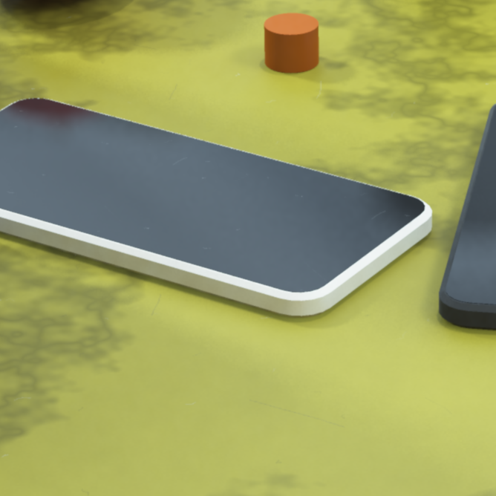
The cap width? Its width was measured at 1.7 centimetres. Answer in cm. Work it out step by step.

True size ≈ 1.7 cm (your figure)
Answer: 1.7 cm
